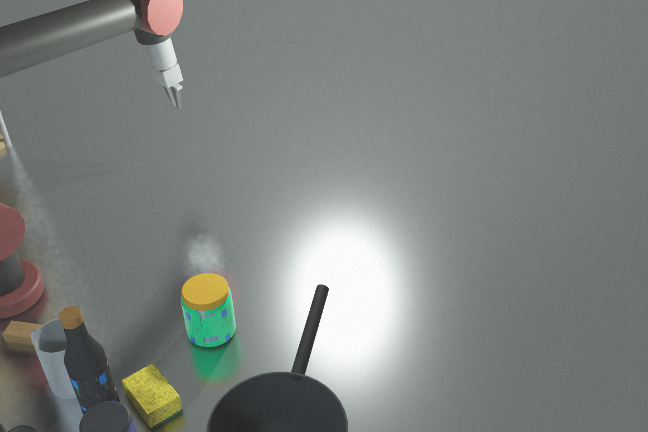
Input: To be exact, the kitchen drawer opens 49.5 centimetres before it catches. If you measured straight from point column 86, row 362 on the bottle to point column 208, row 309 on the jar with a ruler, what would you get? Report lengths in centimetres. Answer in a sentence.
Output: A string stretched from point column 86, row 362 on the bottle to point column 208, row 309 on the jar would measure 22.8 centimetres.
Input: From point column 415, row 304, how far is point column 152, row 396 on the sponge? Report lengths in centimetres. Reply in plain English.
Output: Straight-line distance, point column 152, row 396 on the sponge to point column 415, row 304: 50.4 centimetres.
